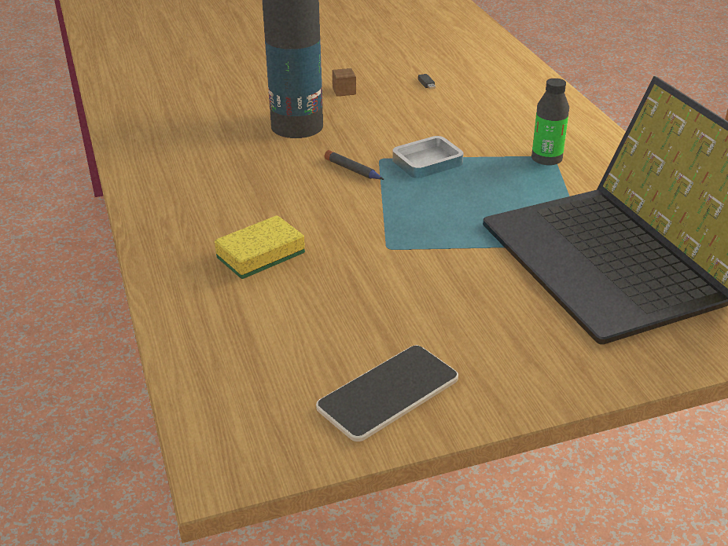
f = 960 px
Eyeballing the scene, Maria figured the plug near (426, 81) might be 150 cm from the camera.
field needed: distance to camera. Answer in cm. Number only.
174.8
